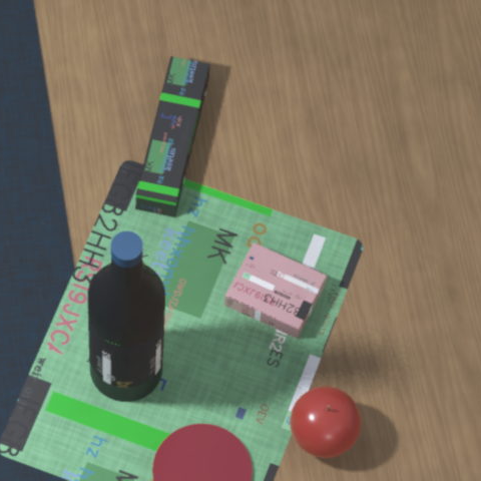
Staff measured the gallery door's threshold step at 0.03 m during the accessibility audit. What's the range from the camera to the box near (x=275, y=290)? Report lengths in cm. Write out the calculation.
Actual span ≈ 8.6 cm
Edges: (238, 273), (312, 307)
Apparent span = √((312 − 238)² + (307 − 273)²) = 81 px
Focal length ≈ 2570 px
Depth = focal length × actual span ÷ apparent span = 2570 × 8.6 ÷ 81 = 272.9 cm
